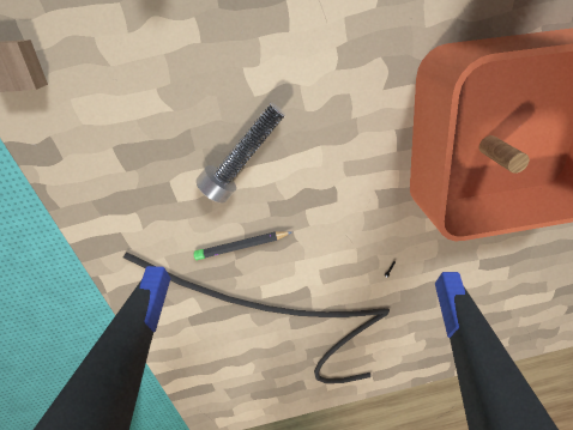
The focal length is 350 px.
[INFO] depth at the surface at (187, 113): 10.8 inches
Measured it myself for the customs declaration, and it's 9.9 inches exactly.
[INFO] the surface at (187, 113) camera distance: 9.9 inches
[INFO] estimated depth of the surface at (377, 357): 16.6 inches
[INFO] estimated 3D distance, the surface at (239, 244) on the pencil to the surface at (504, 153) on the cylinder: 8.7 inches
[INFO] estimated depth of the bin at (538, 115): 10.7 inches
